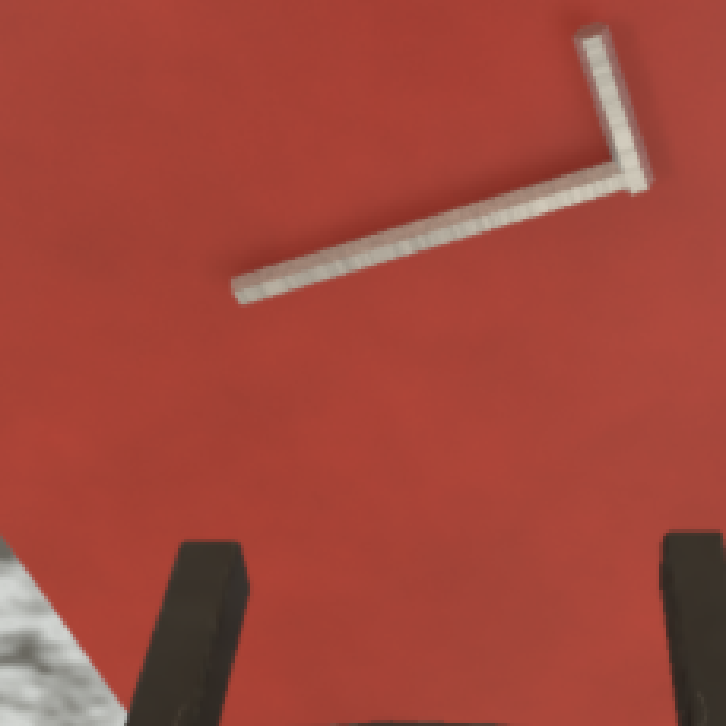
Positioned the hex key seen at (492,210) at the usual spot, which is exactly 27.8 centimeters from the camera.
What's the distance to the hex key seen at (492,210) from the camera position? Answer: 27.8 centimeters
